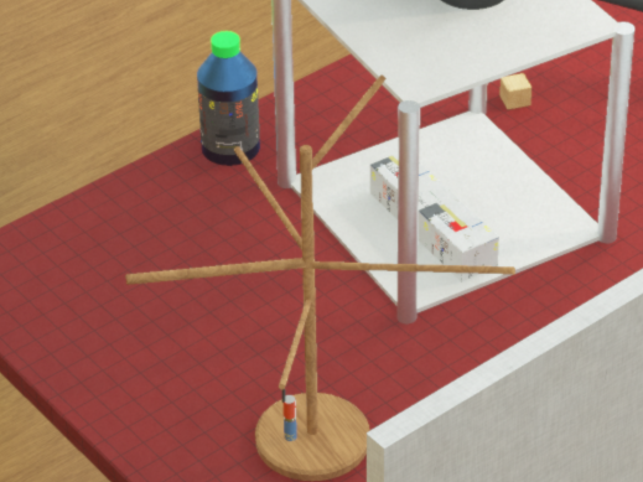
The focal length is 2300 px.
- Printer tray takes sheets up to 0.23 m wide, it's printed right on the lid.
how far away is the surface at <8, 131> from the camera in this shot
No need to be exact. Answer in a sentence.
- It's roughly 4 m from the lens.
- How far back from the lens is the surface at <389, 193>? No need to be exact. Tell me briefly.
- 2.4 m or so.
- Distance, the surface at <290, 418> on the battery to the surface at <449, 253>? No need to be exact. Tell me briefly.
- Around 0.5 m.
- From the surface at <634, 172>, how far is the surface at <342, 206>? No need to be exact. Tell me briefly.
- approx 0.3 m
